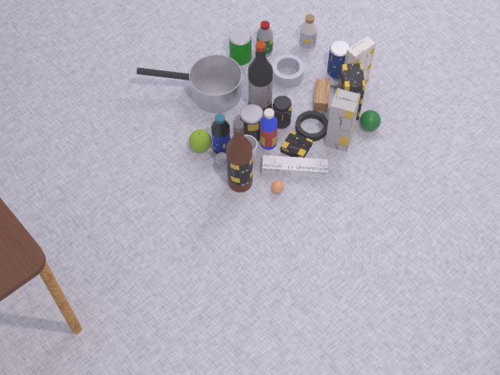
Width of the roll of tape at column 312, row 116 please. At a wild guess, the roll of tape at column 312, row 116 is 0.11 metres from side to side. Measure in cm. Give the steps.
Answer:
Distance from the camera ≈ 243.8 cm
Opposite edges: (297, 117), (326, 131)
Size in pixels = √((326 - 297)² + (131 - 117)²) = 32 px
Focal length ≈ 770 px
Real size = distance from the camera · size in pixels / focal length = 243.8 · 32 / 770 = 10.1 cm
